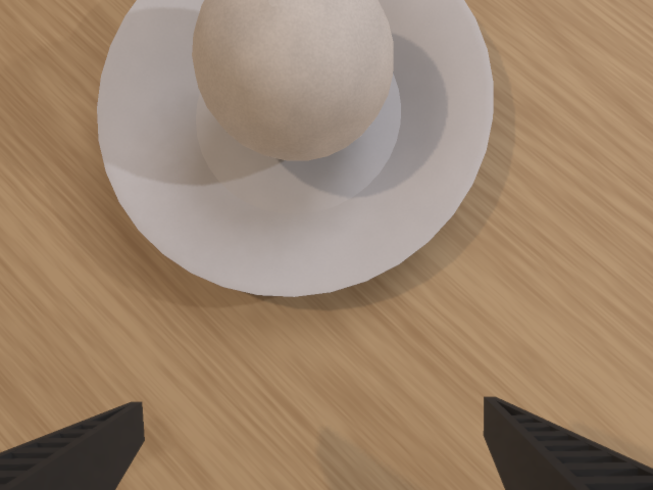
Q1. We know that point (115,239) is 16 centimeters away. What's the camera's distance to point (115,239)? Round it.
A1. 16 centimeters.

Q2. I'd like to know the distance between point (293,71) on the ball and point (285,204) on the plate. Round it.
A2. 5 centimeters.

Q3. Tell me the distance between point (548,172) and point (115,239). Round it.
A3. 13 centimeters.

